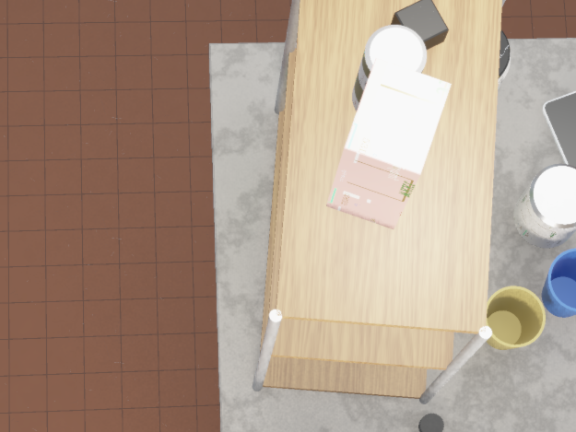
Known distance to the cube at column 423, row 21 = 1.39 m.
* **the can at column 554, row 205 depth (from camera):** 1.68 m.
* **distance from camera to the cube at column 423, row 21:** 1.39 m.
